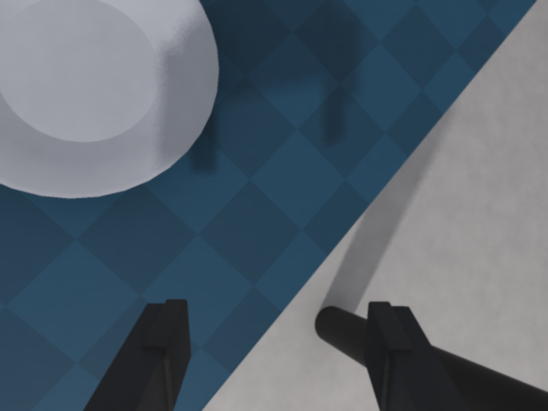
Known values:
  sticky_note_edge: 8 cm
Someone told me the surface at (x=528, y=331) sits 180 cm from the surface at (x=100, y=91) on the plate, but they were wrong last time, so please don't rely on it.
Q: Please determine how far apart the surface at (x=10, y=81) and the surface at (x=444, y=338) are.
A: Around 115.3 cm.
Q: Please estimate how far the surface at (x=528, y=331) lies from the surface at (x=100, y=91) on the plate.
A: Around 135.2 cm.
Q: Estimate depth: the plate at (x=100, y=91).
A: Around 22.2 cm.
